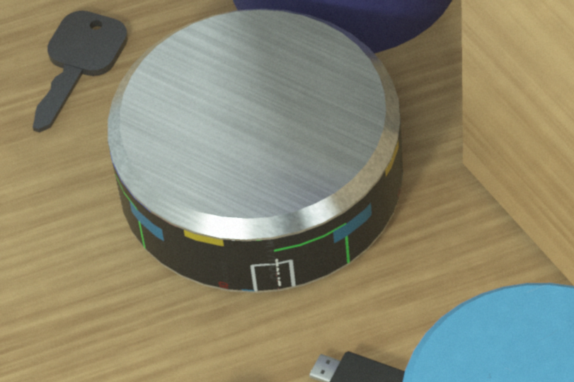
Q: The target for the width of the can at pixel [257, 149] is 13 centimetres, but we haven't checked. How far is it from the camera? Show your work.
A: Real size ≈ 8.3 cm
Endpoints: (112, 161), (400, 140)
Apparent size = √((400 - 112)² + (161 - 140)²) = 289 px
Focal length ≈ 2320 px
Depth = focal length · real size / apparent size = 2320 · 8.3 / 289 = 66.6 cm
